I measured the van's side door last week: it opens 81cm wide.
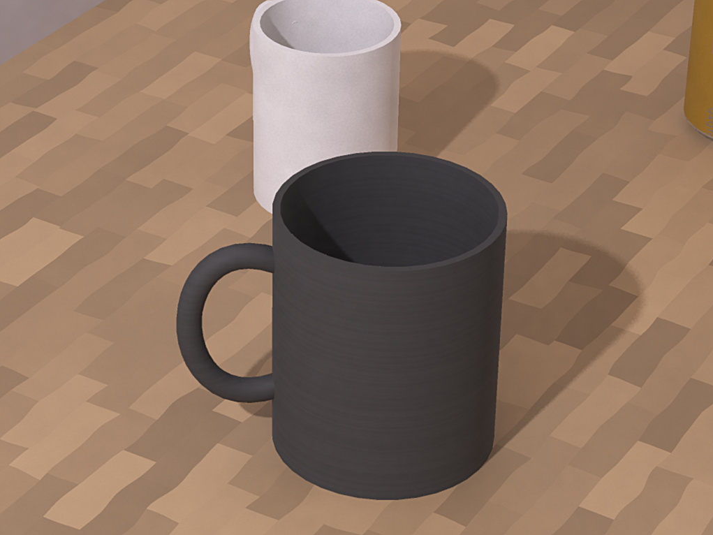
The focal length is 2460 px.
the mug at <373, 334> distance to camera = 89.8cm
